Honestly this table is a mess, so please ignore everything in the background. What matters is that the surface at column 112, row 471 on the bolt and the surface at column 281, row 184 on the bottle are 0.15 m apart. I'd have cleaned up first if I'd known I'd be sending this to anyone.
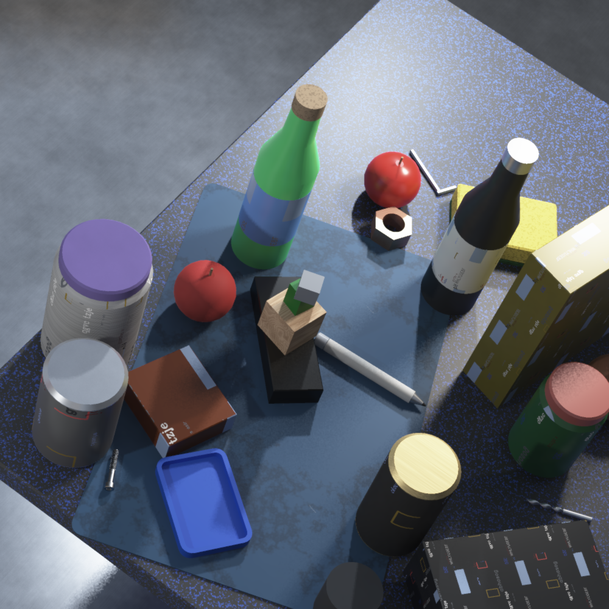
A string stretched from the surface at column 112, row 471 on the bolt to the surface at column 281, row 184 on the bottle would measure 0.15 m.
